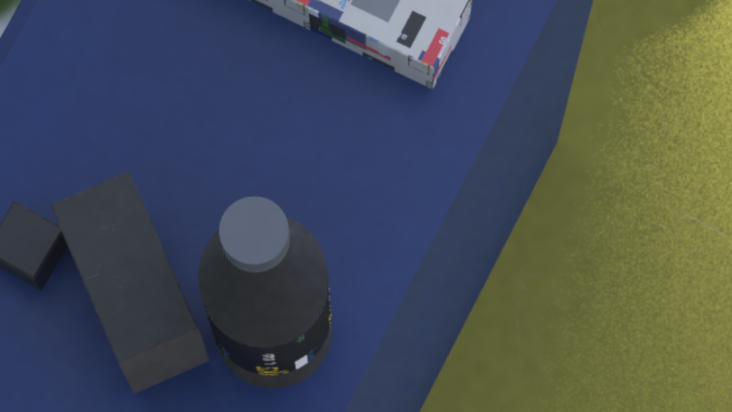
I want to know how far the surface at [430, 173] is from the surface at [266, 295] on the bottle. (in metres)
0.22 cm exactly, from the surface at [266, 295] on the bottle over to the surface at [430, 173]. That 0.22 cm doesn't fit this picture. I'd estimate 0.22 m.
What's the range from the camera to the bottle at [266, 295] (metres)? It's roughly 1.22 m from the lens.
